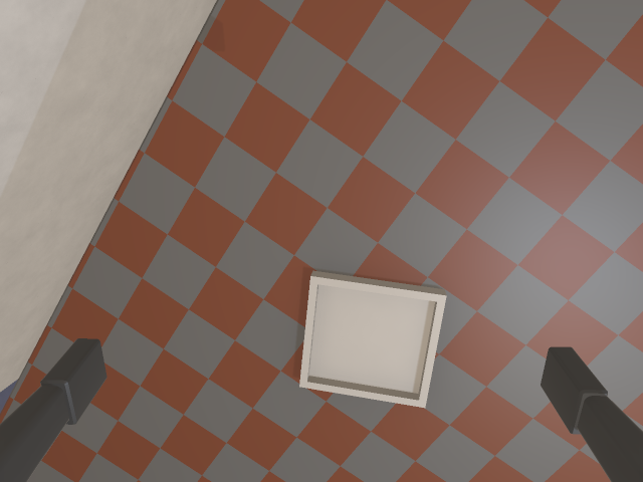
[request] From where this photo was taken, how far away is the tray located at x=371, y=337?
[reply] about 369 mm
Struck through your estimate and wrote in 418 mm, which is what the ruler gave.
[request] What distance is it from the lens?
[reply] 418 mm
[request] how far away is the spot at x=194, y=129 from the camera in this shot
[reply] about 392 mm
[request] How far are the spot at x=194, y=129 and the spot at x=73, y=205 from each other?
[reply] about 886 mm
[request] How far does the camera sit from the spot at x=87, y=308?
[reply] about 453 mm
